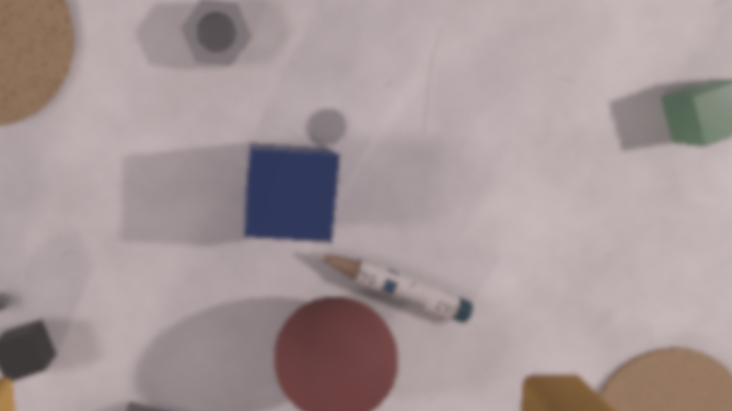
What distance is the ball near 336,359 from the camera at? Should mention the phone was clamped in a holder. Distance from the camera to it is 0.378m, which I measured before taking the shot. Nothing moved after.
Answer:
0.378m
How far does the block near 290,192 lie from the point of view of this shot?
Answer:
0.38m
